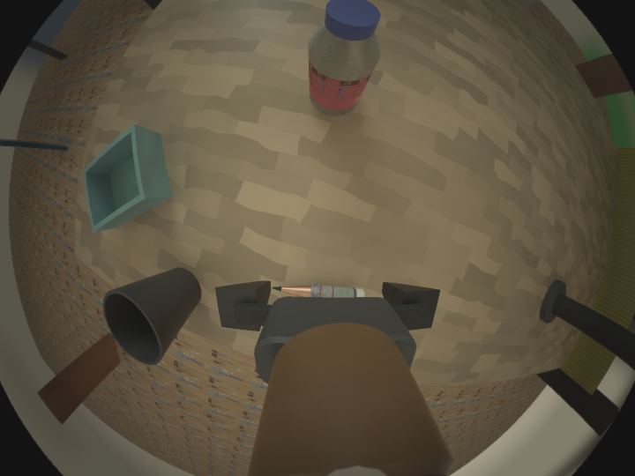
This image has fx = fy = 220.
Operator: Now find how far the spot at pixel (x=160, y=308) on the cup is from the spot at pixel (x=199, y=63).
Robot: 261 mm
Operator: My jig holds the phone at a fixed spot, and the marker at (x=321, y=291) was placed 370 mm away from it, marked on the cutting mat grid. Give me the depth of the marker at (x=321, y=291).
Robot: The depth is 370 mm.
